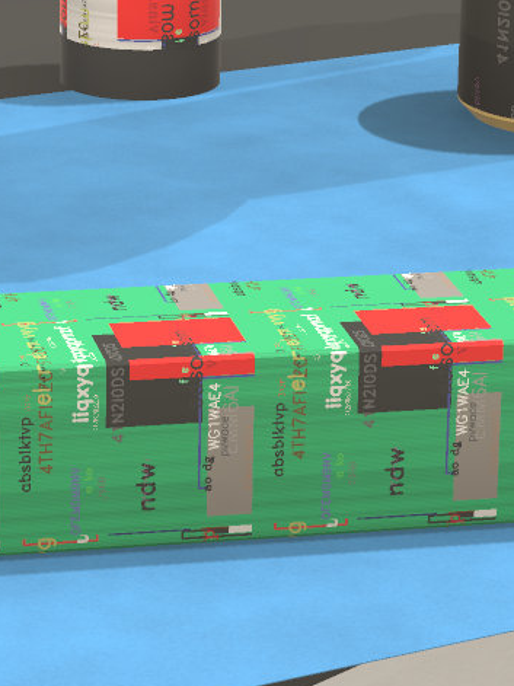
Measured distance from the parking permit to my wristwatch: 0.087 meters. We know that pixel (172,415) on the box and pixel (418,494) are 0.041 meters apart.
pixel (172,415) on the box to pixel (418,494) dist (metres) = 0.041
